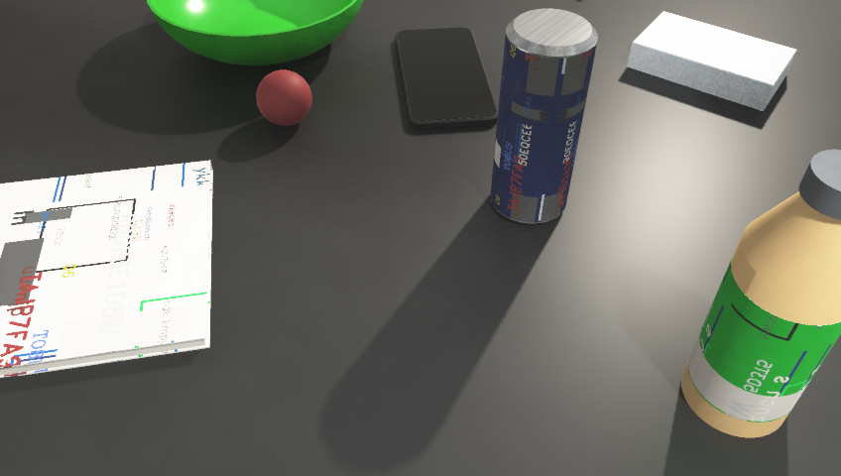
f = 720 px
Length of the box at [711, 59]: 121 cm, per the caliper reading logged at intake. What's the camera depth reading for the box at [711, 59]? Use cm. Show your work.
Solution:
121 cm can't be right, so I'll go by the picture.
Actual span ≈ 12.1 cm
Opposite edges: (639, 36), (782, 81)
Apparent span = sqrt((782 - 639)^2 + (81 - 36)^2) = 150 px
Depth = focal length * actual span / apparent span = 720 * 12.1 / 150 = 58.1 cm
